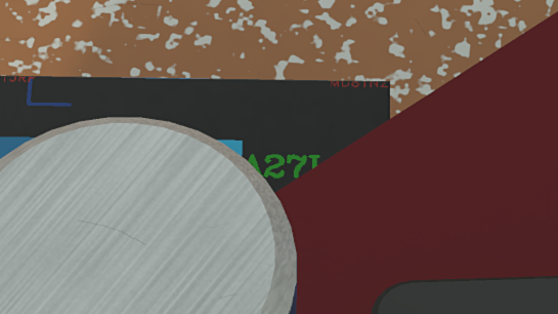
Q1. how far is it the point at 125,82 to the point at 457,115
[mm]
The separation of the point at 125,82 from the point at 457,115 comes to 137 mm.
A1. I get 137 mm.

